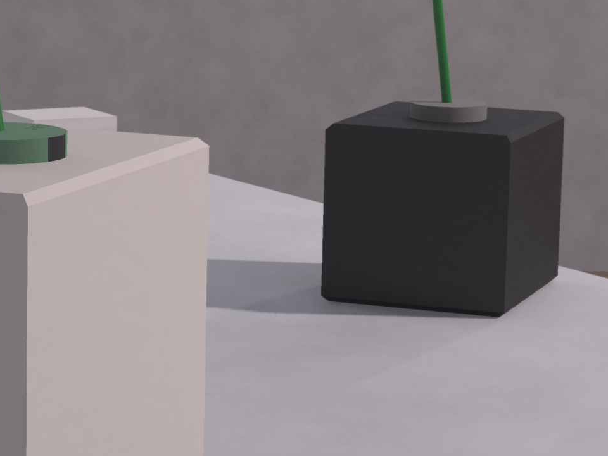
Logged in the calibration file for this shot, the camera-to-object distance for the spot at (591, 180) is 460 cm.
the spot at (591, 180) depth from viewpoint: 460 cm
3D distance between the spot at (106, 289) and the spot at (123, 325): 1.3 cm
